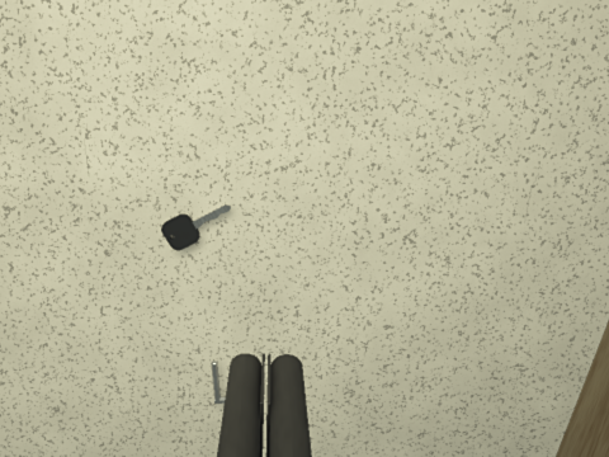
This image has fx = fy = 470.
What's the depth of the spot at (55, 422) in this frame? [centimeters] around 42 cm
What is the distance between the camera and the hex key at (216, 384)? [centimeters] around 41 cm
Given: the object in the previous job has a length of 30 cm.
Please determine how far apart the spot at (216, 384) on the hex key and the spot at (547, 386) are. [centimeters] around 30 cm
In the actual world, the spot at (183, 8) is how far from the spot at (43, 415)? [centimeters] around 37 cm
